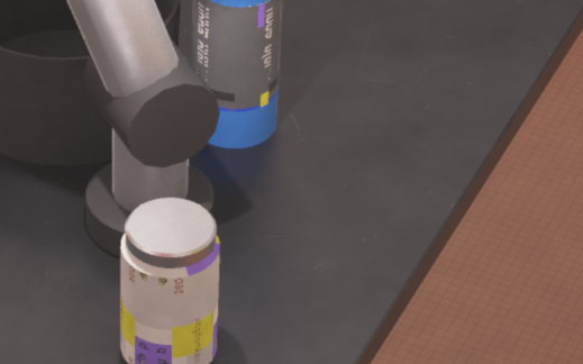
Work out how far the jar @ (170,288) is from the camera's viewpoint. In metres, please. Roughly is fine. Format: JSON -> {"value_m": 2.1}
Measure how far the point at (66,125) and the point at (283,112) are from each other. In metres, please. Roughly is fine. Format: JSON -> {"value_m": 0.2}
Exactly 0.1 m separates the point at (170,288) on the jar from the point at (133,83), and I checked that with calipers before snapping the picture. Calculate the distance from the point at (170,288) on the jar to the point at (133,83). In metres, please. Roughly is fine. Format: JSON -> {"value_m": 0.1}
